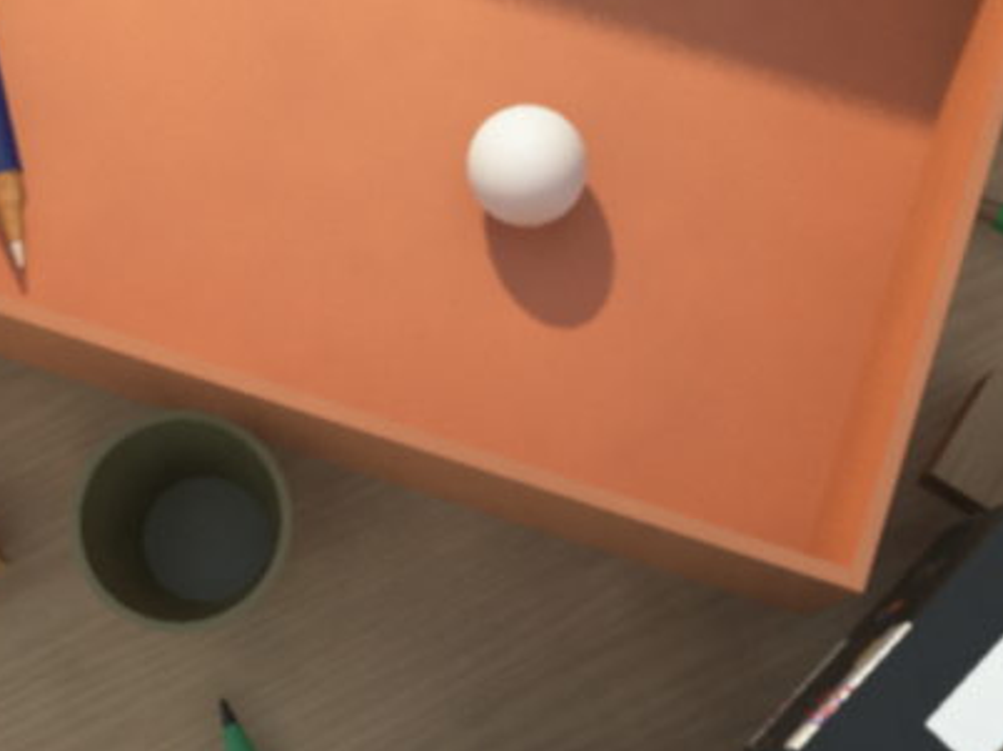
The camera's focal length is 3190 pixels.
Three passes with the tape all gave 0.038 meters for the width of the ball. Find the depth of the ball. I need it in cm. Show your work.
Real size = 3.8 cm, as given
Edge pixels: (484, 124), (567, 207)
Size in pixels = sqrt((567 - 484)^2 + (207 - 124)^2) = 117 px
Depth = focal length * real size / size in pixels = 3190 * 3.8 / 117 = 103.6 cm
